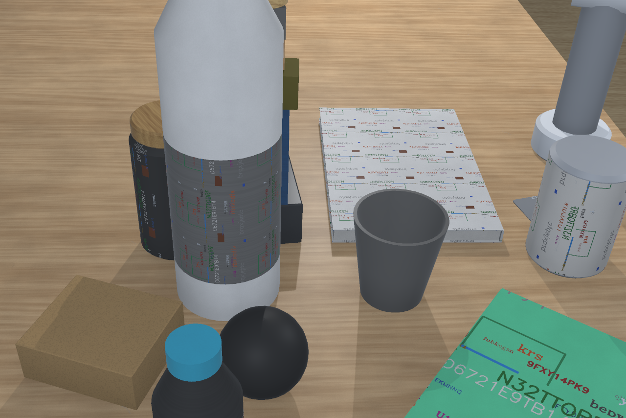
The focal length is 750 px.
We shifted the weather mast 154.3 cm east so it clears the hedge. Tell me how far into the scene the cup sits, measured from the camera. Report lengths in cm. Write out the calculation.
Physical size ≈ 6.7 cm
Opposite edges: (355, 234), (433, 264)
Apparent size = √((433 − 355)² + (264 − 234)²) = 84 px
Depth = focal length × physical size / apparent size = 750 × 6.7 / 84 = 59.8 cm
